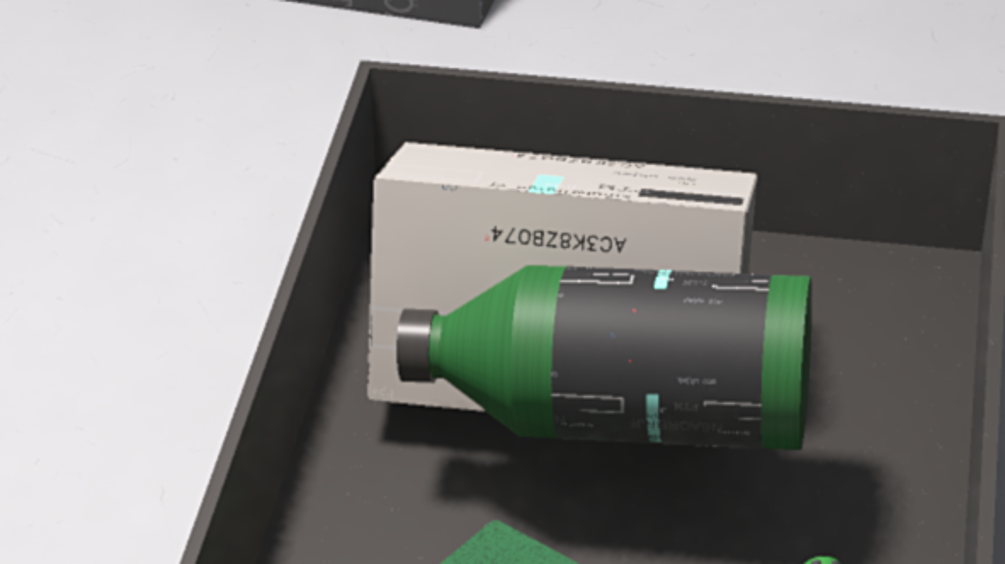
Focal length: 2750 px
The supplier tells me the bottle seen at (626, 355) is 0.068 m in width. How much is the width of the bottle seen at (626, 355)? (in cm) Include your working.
Actual size ≈ 6.8 cm (from the question)
So the width is 6.8 cm.
